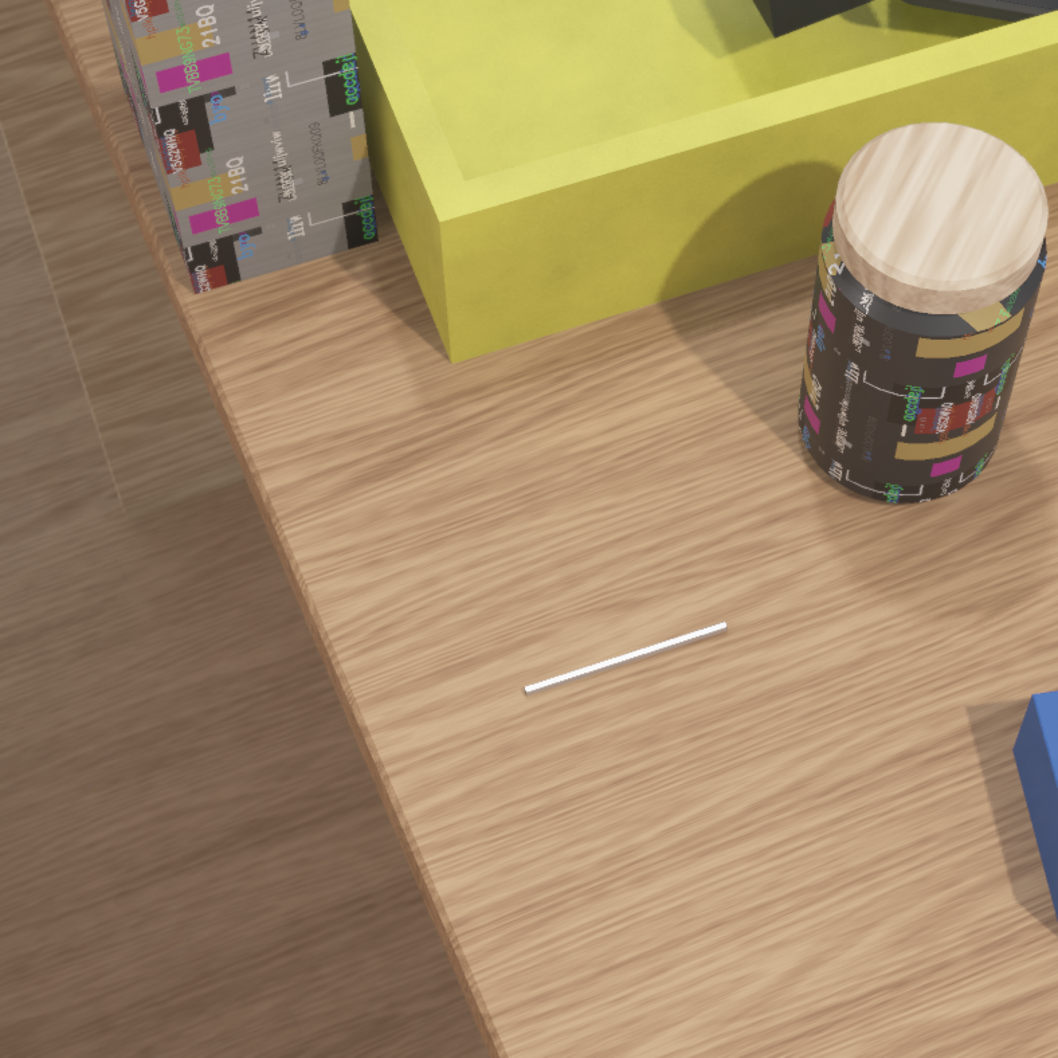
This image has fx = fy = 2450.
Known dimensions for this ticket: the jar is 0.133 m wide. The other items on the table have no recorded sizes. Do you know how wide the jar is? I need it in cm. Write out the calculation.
Actual size = 13.3 cm (given)
So the width is 13.3 cm.
